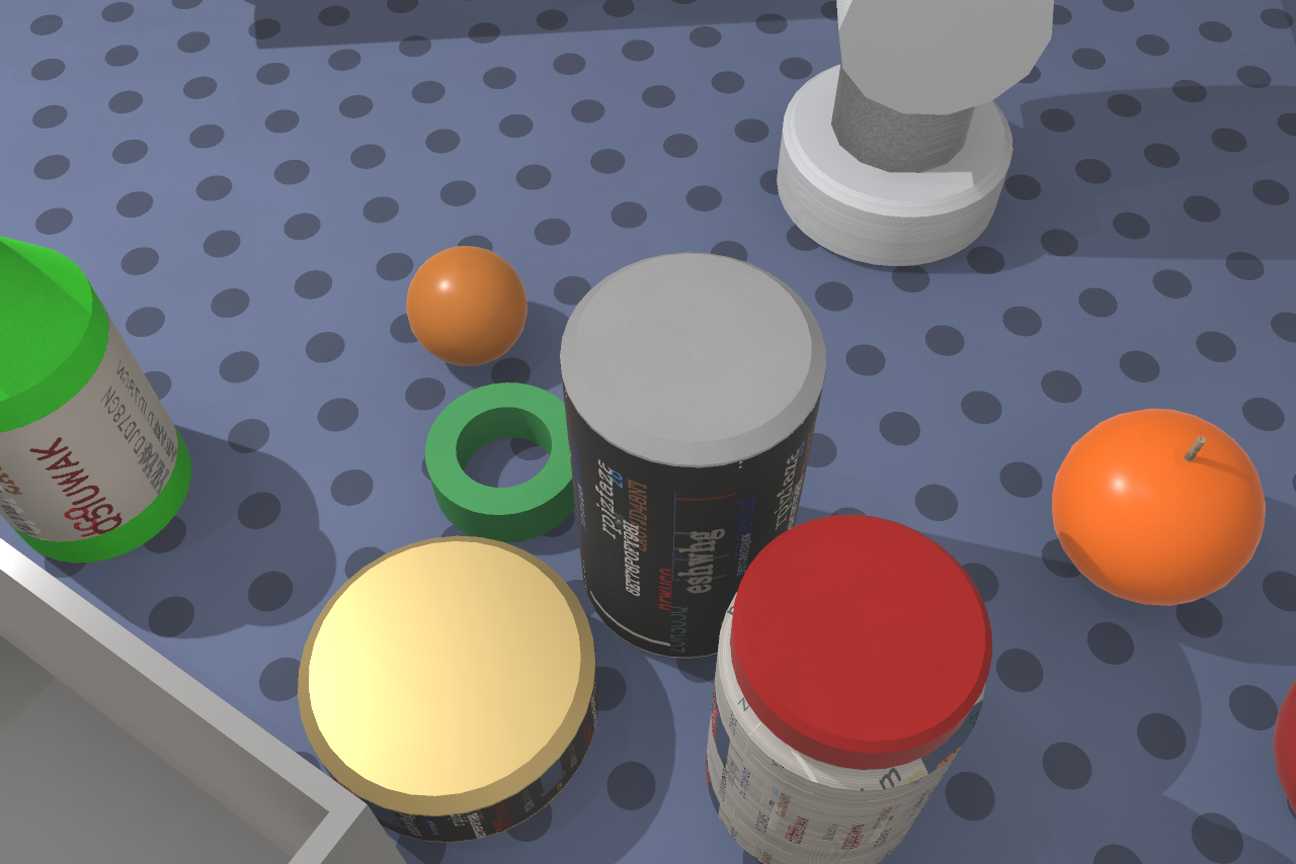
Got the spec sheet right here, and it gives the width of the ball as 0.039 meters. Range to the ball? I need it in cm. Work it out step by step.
True size = 3.9 cm (from the question)
Endpoints: (406, 306), (527, 306)
Size in pixels = 527 - 406 = 121 px
Focal length ~ 1210 px
Distance from the camera = focal length * true size / size in pixels = 1210 * 3.9 / 121 = 39.0 cm
